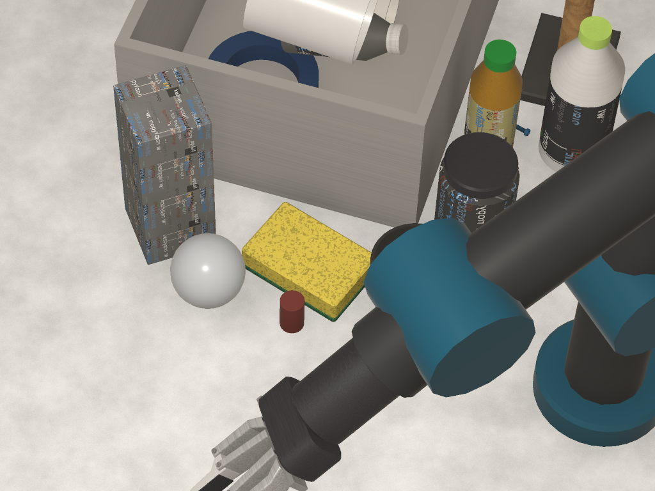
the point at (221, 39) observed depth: 2.2 metres.
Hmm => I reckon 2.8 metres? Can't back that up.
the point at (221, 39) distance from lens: 2.2 metres.
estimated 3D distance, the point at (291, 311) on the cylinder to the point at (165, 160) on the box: 0.2 metres.
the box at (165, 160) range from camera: 2 metres.
